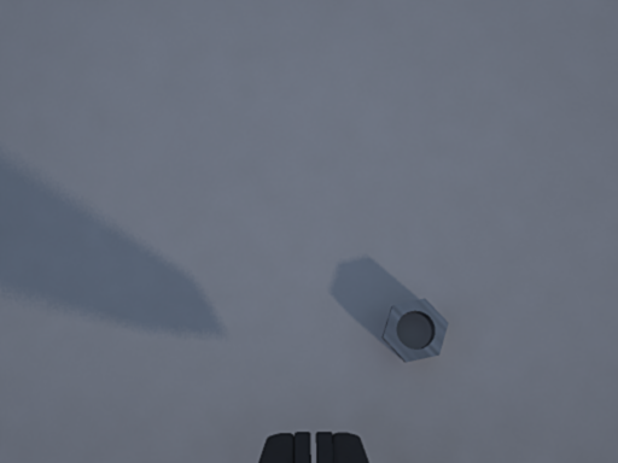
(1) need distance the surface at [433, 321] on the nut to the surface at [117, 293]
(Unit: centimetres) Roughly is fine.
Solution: 6 centimeters
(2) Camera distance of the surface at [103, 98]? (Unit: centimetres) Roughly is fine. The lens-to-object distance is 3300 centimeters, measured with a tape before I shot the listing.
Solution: Roughly 12 centimeters. The 3300 centimeters figure must have the wrong number or unit.
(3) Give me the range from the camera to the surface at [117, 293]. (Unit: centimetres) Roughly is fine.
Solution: 11 centimeters
